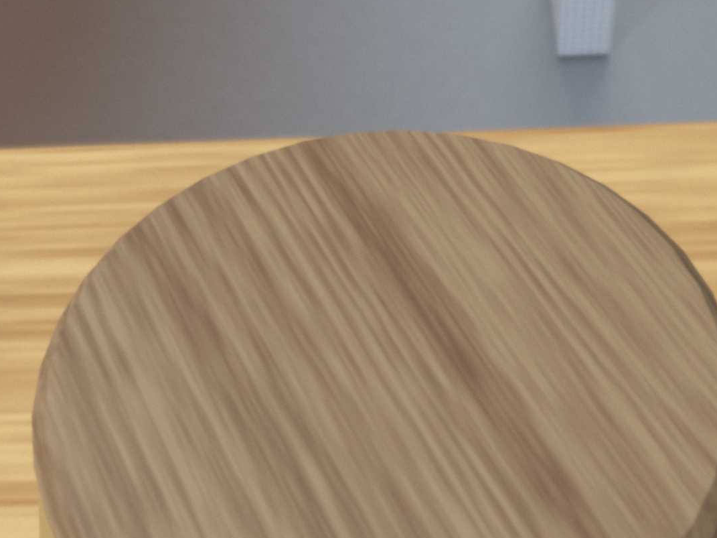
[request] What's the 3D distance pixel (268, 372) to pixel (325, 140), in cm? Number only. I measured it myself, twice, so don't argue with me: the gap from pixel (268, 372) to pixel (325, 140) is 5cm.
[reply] 5
